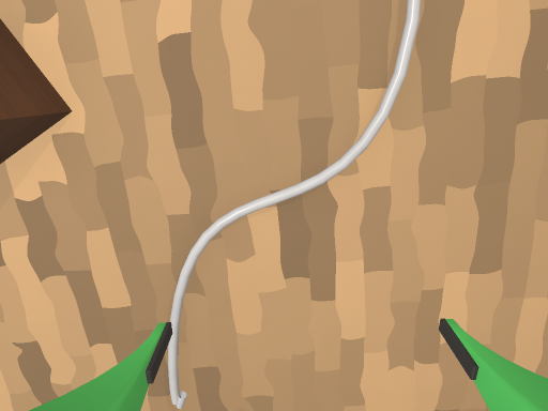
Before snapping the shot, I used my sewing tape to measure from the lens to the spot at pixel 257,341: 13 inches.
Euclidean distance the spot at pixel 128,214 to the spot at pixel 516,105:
12 inches
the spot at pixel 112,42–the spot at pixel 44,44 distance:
2 inches
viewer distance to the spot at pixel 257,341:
13 inches
